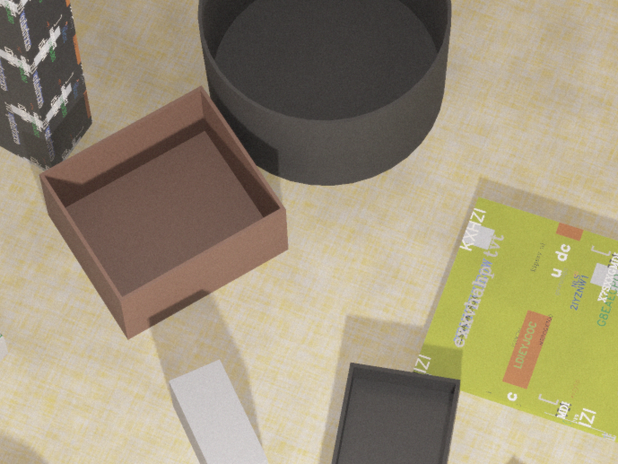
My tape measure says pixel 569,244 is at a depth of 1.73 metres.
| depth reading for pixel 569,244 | 1.73 metres |
